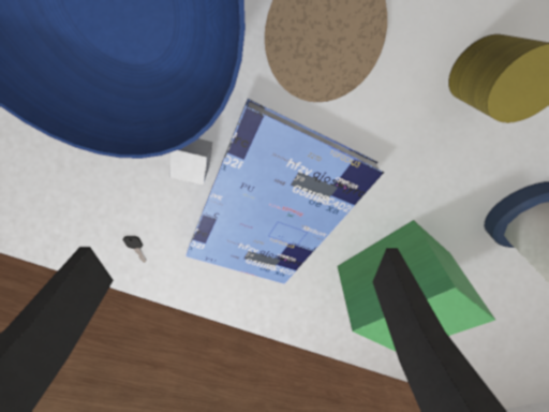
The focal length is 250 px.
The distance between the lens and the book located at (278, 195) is 26 cm.
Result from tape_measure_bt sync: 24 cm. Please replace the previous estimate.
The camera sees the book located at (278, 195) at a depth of 24 cm.
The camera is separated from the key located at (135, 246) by 31 cm.
